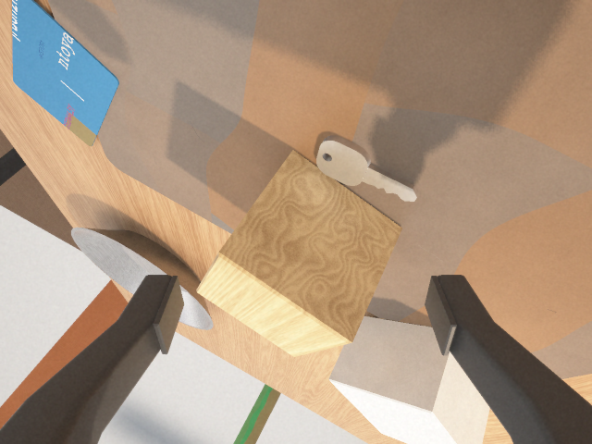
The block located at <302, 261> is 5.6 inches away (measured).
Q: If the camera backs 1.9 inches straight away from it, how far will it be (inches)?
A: 7.5
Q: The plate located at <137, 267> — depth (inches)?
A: 16.1
